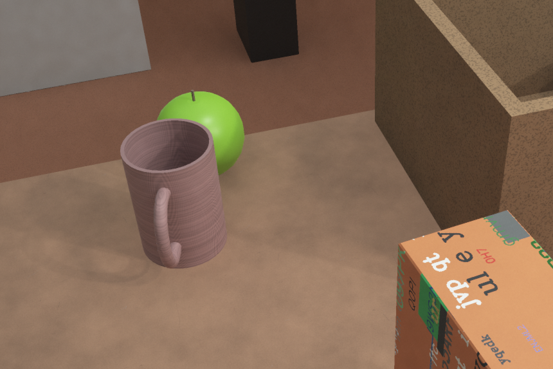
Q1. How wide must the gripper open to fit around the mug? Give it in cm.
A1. 6.9

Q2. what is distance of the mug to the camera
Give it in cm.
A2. 63.7

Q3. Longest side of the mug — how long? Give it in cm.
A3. 12

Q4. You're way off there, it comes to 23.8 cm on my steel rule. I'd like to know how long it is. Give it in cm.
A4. 23.8

